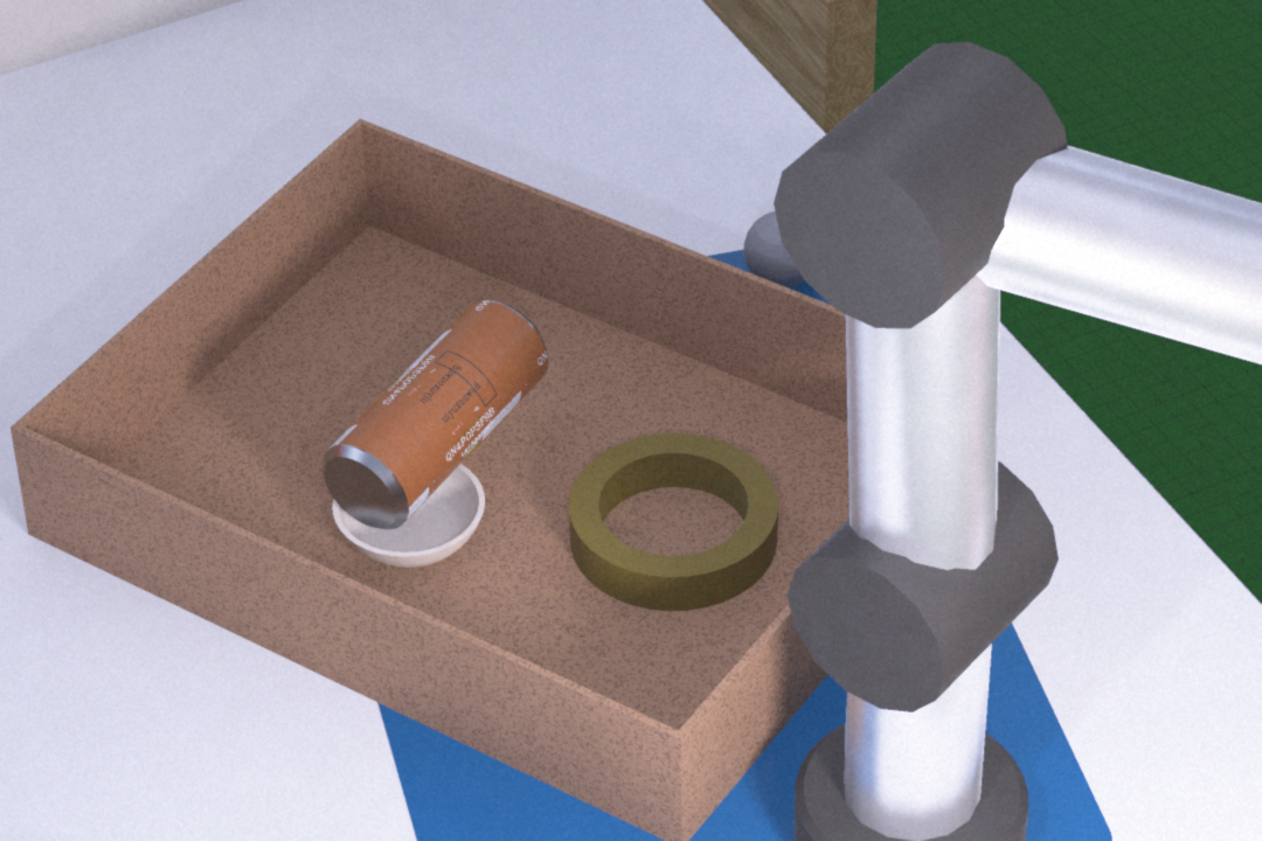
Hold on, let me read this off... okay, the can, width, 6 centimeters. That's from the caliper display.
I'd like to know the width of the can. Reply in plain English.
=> Measured across, the can comes to 6 centimeters.
